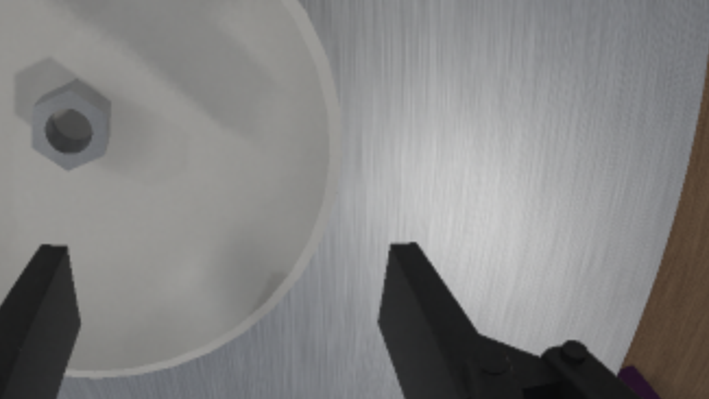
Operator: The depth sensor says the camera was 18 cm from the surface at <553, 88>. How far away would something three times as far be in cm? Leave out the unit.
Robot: 54
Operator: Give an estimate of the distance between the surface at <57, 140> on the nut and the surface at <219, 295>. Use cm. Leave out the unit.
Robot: 6.4
